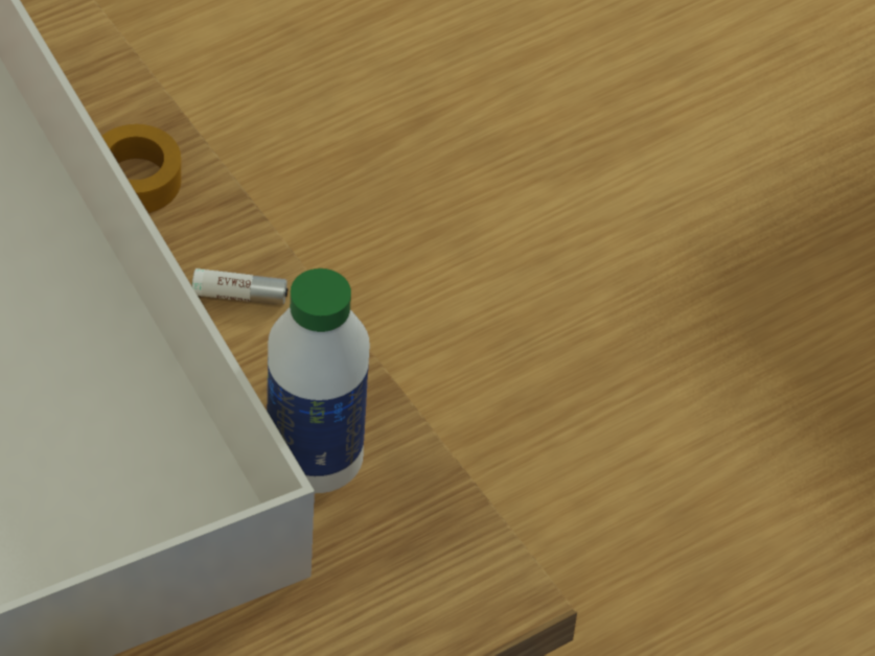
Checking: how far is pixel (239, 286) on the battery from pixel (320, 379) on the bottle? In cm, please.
Around 16 cm.
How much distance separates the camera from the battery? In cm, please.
Around 176 cm.
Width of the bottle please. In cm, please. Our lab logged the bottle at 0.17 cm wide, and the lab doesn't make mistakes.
0.17 cm can't be right. It looks like about 5 cm.
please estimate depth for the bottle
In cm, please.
Around 161 cm.
